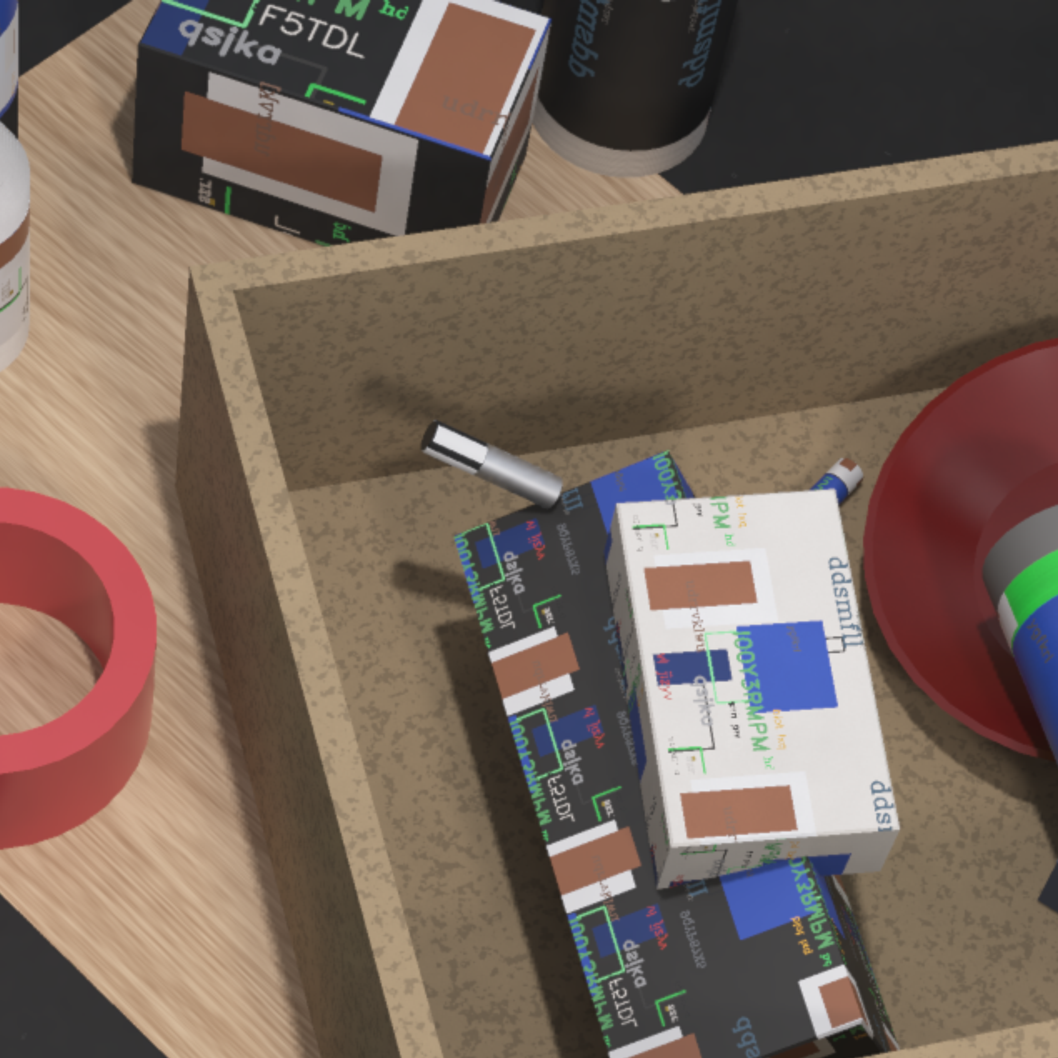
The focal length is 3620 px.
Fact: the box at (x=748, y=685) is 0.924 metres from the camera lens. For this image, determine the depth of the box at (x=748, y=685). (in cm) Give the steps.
Distance from the camera ≈ 92.4 cm (from the question)
So the depth is 92.4 cm.
